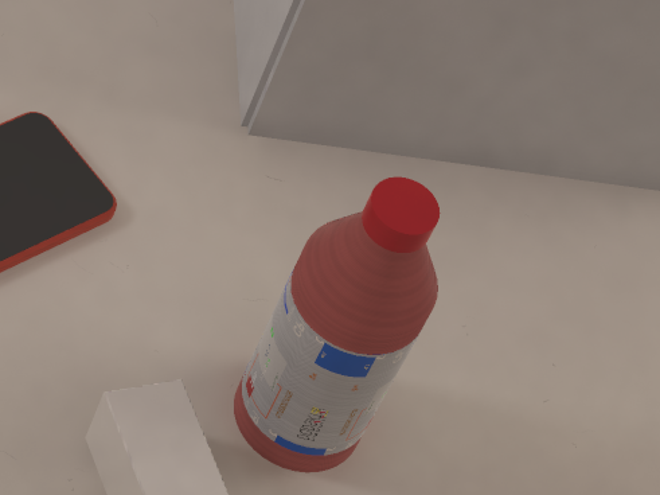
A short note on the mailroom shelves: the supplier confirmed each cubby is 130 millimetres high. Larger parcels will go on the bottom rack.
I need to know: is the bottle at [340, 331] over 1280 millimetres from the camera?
No
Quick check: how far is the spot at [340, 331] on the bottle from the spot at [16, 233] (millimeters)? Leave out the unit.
189
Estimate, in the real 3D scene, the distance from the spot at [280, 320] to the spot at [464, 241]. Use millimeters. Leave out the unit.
189
